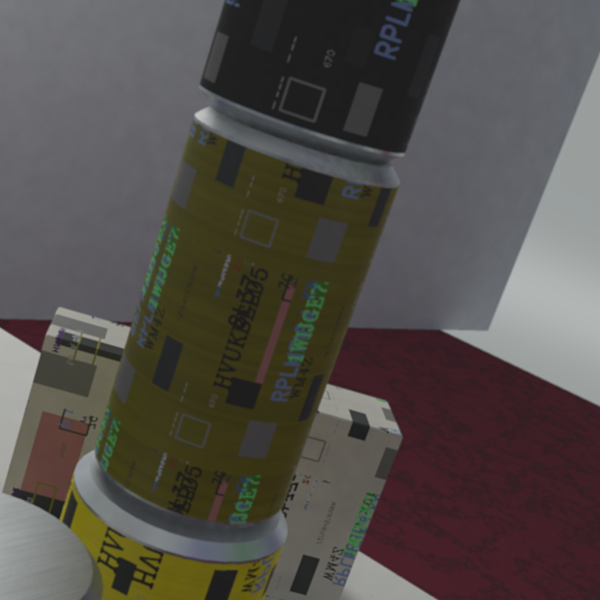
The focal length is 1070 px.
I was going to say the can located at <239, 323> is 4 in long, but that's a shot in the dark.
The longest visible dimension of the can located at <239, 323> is 5 in.
